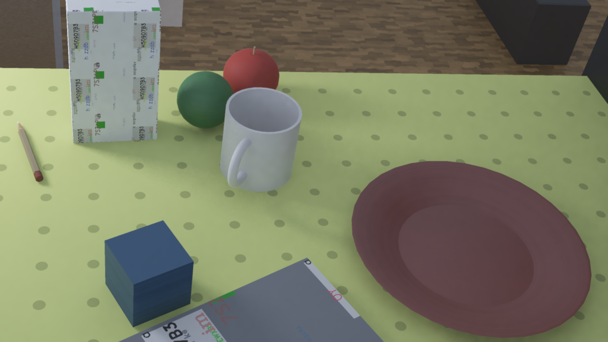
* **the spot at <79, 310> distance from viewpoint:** 759 mm
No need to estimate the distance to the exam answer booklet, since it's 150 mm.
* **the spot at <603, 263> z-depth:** 906 mm
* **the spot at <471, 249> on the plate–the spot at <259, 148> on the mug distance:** 250 mm
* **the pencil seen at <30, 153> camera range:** 896 mm
